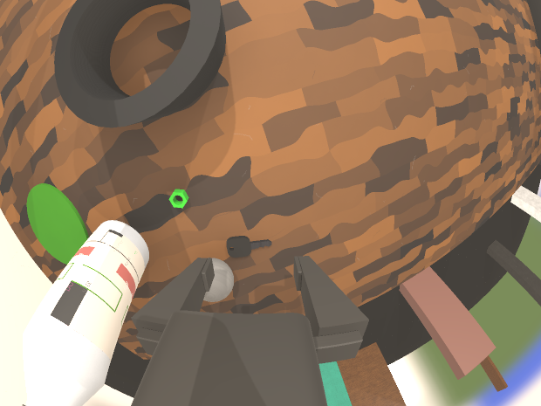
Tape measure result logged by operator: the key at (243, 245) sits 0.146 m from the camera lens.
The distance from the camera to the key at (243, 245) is 0.146 m.
